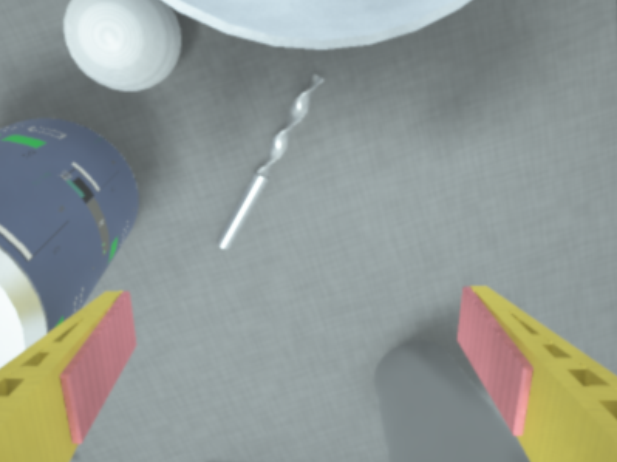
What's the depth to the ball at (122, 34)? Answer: It's roughly 150 mm from the lens.
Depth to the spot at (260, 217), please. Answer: Depth: 230 mm.
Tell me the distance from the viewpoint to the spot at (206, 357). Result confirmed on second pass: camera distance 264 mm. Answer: The answer is 264 mm.
